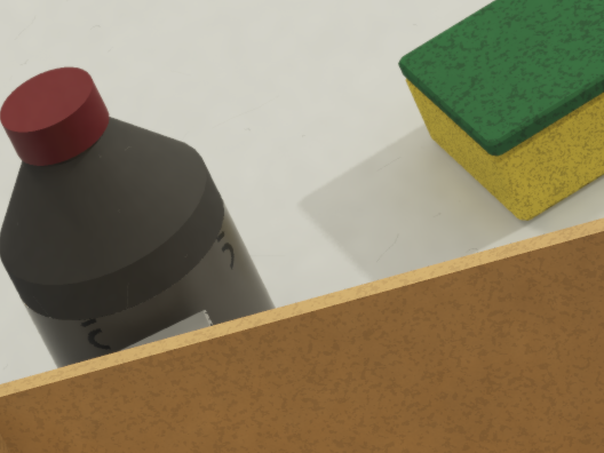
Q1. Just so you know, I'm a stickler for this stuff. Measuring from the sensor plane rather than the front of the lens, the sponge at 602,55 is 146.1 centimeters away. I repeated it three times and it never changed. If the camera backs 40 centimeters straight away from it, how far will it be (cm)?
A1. 186.1

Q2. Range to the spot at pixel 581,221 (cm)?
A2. 145.5

